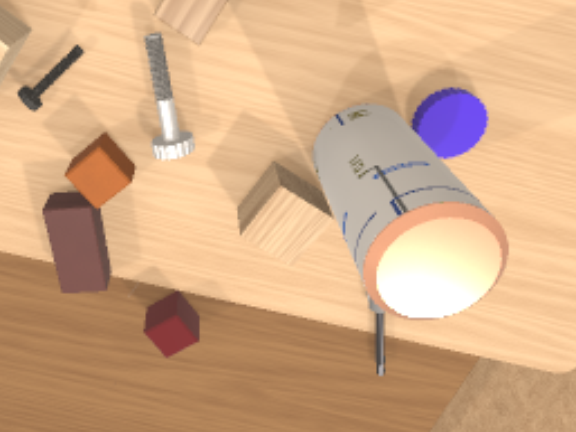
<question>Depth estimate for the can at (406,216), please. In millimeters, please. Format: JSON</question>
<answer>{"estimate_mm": 235}</answer>
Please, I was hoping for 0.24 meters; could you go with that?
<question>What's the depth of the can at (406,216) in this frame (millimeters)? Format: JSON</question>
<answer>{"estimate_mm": 235}</answer>
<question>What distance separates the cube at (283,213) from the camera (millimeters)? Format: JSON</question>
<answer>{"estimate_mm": 334}</answer>
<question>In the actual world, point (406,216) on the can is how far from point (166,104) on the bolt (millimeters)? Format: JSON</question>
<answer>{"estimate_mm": 148}</answer>
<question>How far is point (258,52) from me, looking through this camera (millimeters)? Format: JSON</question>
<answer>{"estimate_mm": 330}</answer>
